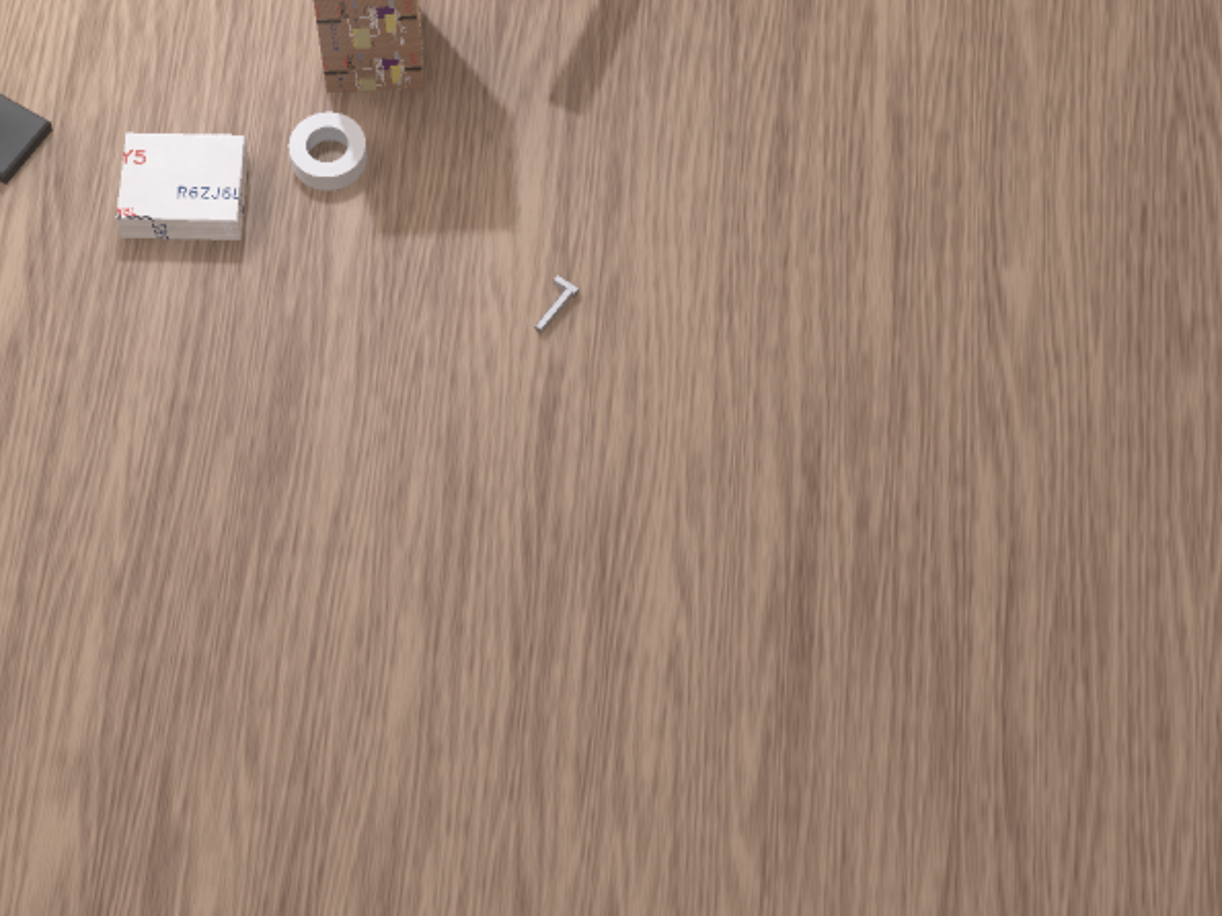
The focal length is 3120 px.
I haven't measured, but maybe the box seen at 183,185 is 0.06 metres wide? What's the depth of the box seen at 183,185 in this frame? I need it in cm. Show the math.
Real span ≈ 9.1 cm
Edge pixels: (122, 184), (245, 188)
Span in pixels = sqrt((245 - 122)^2 + (188 - 184)^2) = 123 px
Distance from the camera = focal length * real span / span in pixels = 3120 * 9.1 / 123 = 230.8 cm
